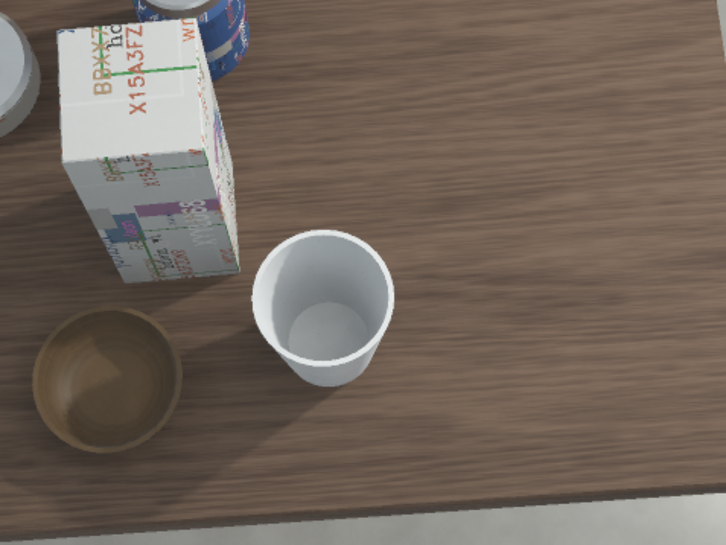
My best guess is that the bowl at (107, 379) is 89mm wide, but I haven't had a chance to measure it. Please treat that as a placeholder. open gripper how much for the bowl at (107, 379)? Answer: 90mm.
